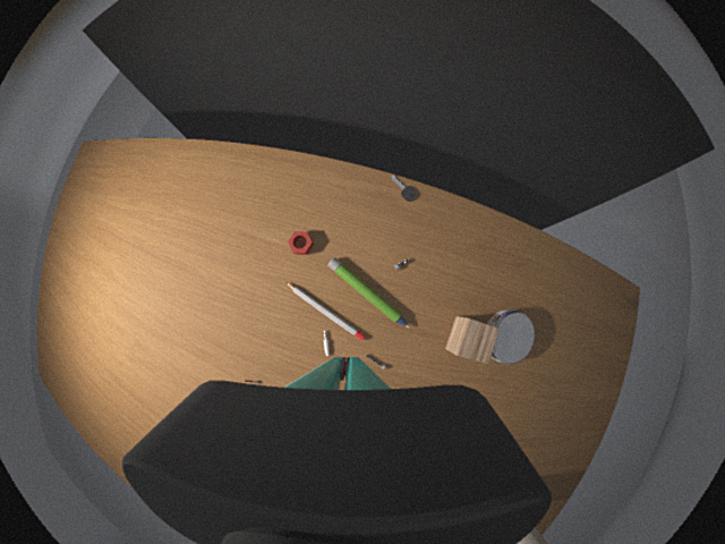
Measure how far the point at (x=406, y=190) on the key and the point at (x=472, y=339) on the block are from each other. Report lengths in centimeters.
approximately 24.4 cm
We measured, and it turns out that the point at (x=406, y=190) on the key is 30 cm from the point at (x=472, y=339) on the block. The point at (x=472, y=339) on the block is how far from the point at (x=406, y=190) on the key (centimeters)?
30 cm
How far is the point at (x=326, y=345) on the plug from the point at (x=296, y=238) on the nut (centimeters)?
approximately 20.1 cm
